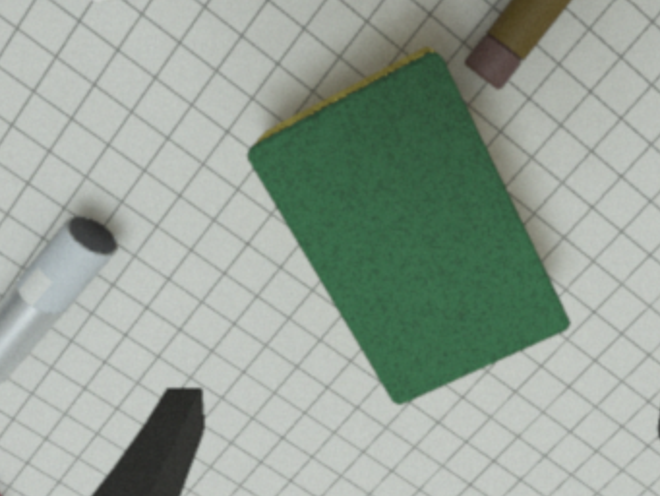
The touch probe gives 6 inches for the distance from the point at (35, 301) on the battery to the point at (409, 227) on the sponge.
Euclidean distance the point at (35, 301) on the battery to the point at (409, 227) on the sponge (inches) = 6
